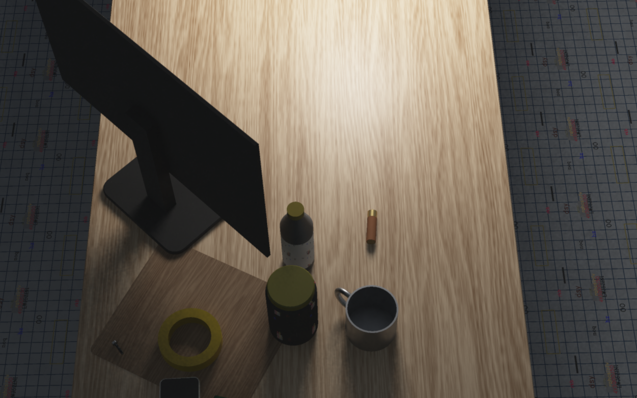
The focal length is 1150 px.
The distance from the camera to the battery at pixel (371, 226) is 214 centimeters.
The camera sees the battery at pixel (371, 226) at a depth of 214 centimeters.
